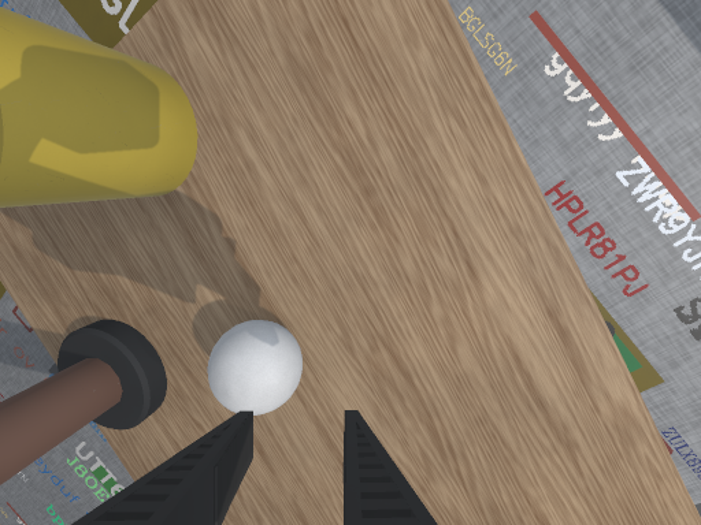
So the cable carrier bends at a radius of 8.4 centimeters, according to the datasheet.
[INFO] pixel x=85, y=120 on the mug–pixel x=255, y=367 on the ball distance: 14 centimeters
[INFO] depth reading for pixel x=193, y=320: 25.5 centimeters
